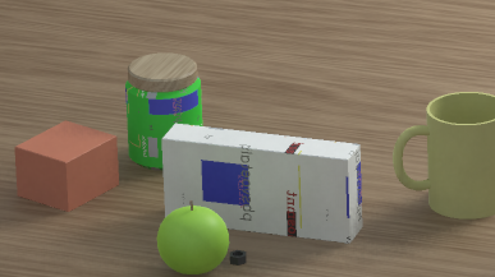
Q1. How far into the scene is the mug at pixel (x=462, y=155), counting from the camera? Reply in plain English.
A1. The mug at pixel (x=462, y=155) sits 4.9 metres from the camera.

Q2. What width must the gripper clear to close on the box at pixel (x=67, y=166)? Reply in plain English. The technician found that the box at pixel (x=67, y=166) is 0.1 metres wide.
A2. The box at pixel (x=67, y=166) has a width of 0.1 metres.

